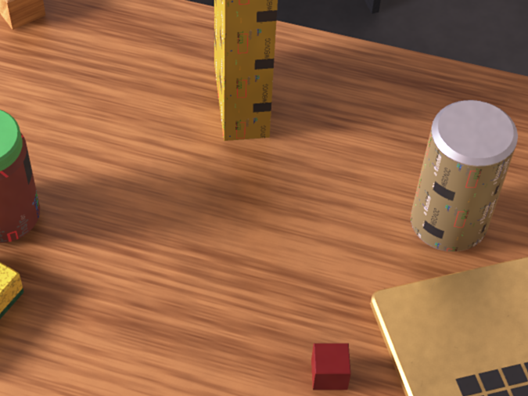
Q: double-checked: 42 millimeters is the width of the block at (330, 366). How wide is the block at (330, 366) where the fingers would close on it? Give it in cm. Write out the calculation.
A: Actual size = 4.2 cm (your figure)
Answer: 4.2 cm
